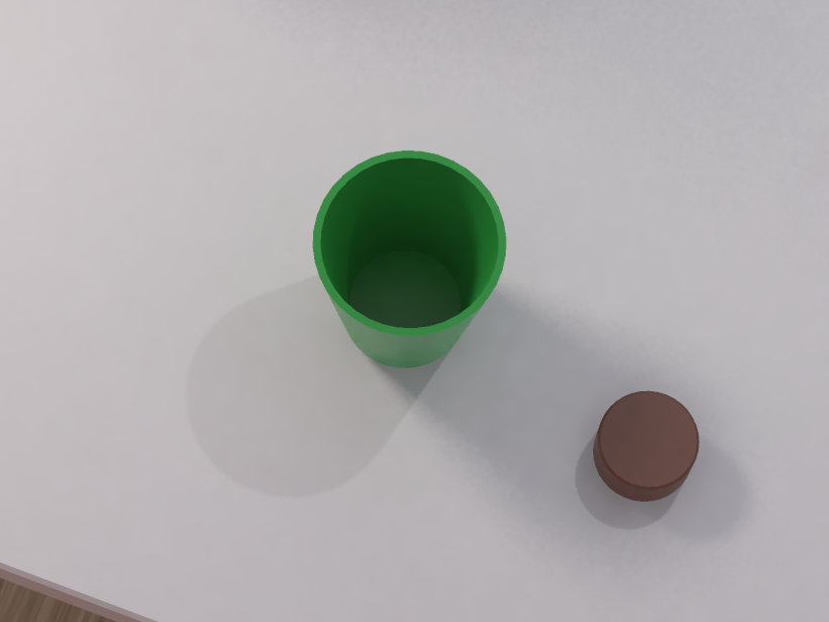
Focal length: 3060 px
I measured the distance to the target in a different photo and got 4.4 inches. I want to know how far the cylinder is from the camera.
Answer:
47.1 inches
